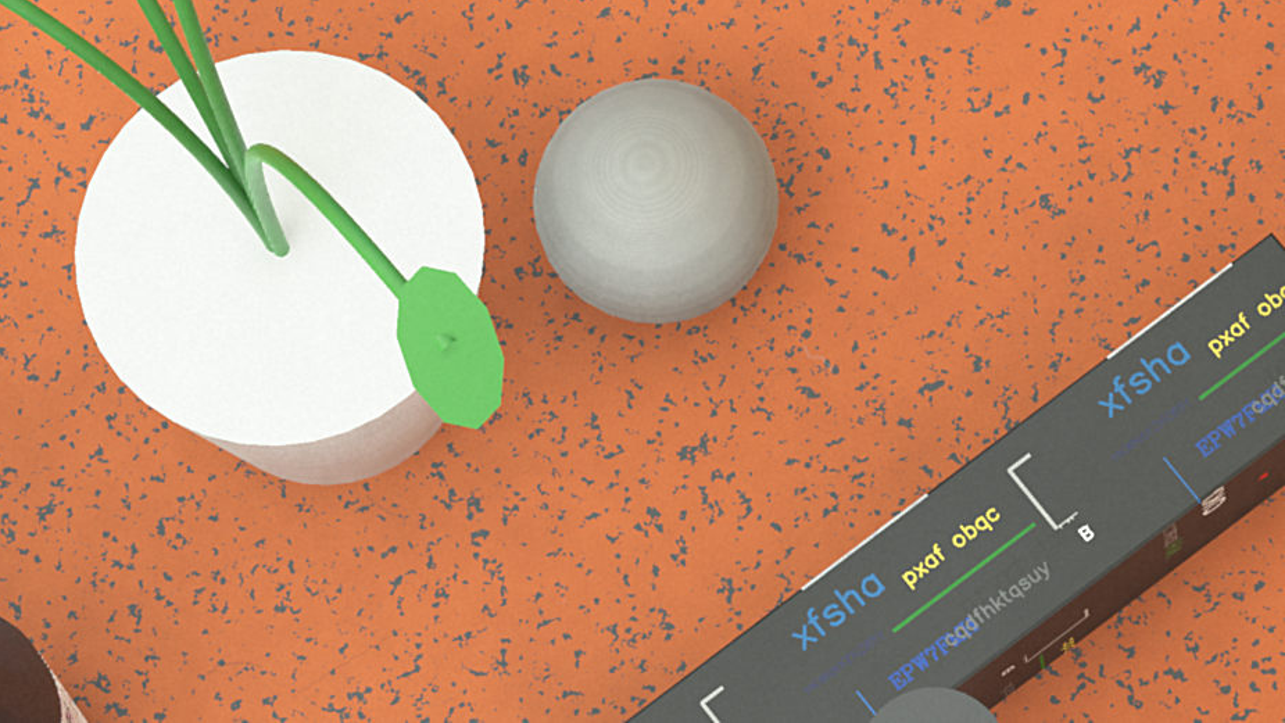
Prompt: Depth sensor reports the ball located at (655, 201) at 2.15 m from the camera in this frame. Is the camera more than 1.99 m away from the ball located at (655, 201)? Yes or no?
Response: Yes

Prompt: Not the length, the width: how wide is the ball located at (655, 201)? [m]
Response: 0.07 m

